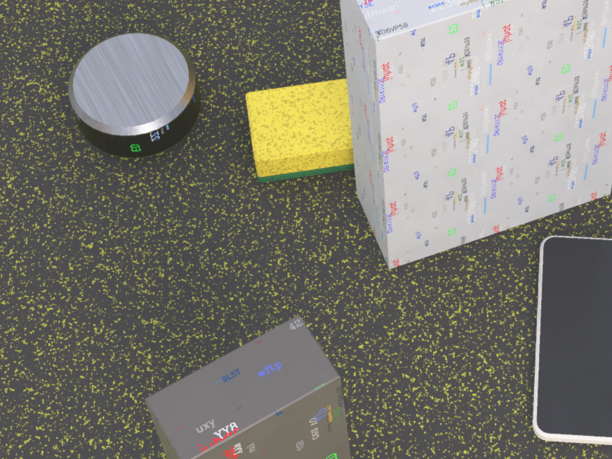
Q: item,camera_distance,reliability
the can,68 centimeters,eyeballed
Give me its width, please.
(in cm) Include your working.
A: Depth: about 106.1 cm
Opposite edges: (74, 115), (195, 75)
Apparent size = sqrt((195 - 74)^2 + (115 - 75)^2) = 127 px
Focal length: about 1600 px
Actual size = depth * apparent size / focal length = 106.1 * 127 / 1600 = 8.4 cm
